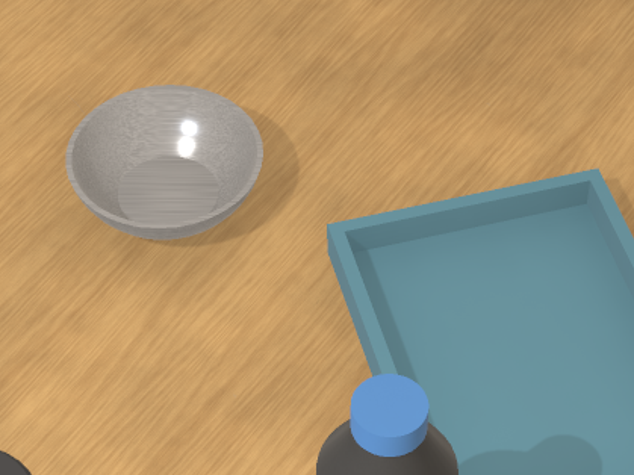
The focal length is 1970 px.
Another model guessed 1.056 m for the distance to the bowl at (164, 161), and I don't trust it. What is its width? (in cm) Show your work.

Distance from the camera ≈ 99.6 cm
Opposite edges: (65, 162), (261, 162)
Span in the image = 261 − 65 = 196 px
Real span = distance from the camera × span in the image / focal length = 99.6 × 196 / 1970 = 9.9 cm
